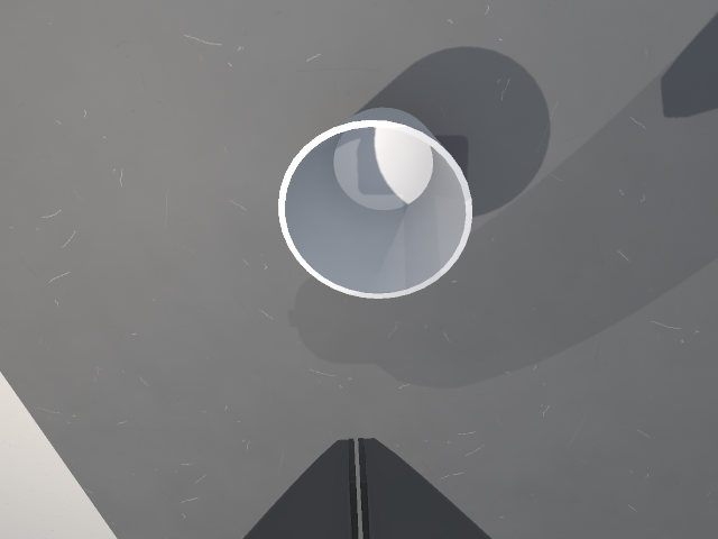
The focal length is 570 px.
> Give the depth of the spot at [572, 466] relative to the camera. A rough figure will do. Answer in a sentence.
The distance from the camera to the spot at [572, 466] is 44 centimeters.
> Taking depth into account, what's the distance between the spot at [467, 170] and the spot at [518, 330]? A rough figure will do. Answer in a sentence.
From the spot at [467, 170] to the spot at [518, 330] it is 12 centimeters.
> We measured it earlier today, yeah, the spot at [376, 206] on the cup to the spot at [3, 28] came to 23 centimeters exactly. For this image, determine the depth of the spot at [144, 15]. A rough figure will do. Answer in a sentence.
The spot at [144, 15] sits 30 centimeters from the camera.
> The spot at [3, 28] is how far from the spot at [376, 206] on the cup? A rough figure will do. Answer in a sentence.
The spot at [376, 206] on the cup and the spot at [3, 28] are 23 centimeters apart.
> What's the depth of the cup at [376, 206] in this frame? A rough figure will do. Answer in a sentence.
The cup at [376, 206] has a depth from the camera of 34 centimeters.
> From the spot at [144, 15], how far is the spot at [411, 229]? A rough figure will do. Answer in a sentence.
From the spot at [144, 15] to the spot at [411, 229] it is 18 centimeters.
